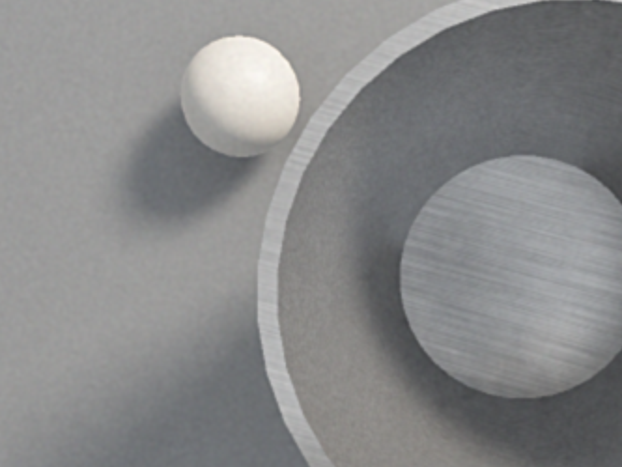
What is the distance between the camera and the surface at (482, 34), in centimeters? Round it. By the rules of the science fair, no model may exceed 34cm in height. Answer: 14
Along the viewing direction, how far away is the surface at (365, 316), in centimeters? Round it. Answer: 18
